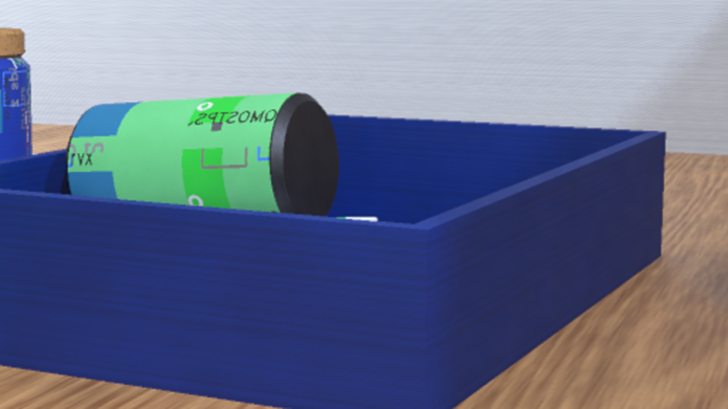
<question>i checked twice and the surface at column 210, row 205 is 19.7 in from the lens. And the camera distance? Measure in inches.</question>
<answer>19.7 in</answer>
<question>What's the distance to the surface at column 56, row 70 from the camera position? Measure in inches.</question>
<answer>46.2 in</answer>
